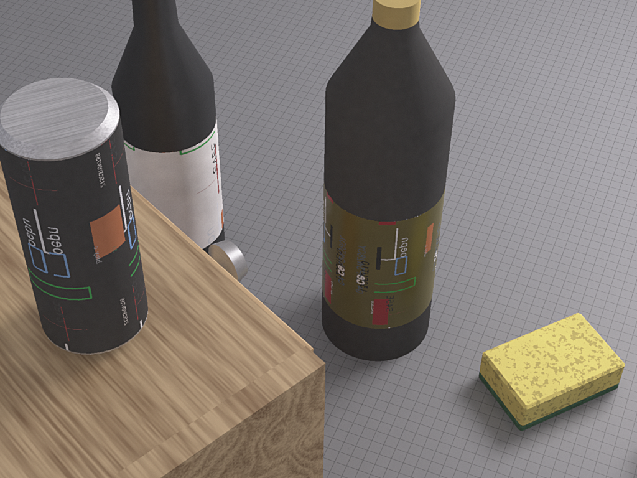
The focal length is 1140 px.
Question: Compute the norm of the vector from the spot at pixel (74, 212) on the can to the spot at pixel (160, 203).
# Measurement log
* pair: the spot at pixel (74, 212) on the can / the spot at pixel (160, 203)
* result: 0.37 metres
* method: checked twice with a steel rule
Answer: Straight line: 0.37 metres.

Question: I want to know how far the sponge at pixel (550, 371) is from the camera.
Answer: It's 0.792 metres away.

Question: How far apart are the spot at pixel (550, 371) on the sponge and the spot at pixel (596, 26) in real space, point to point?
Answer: Straight line: 0.467 metres.

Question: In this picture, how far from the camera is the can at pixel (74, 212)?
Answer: The camera is 0.449 metres from the can at pixel (74, 212).

